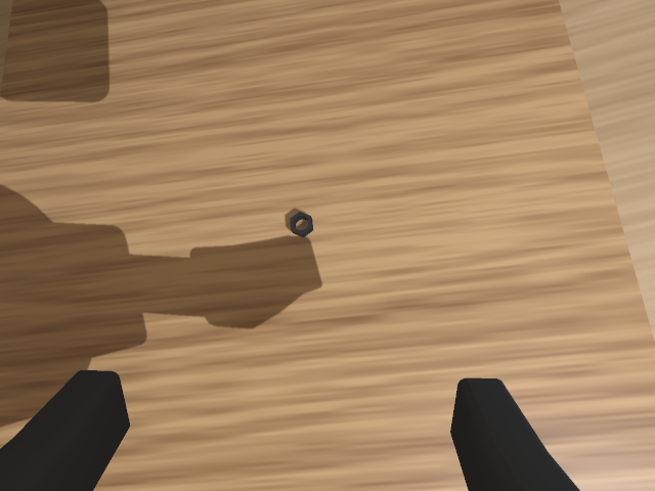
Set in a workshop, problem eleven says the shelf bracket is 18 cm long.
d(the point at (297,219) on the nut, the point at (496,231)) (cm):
8.8
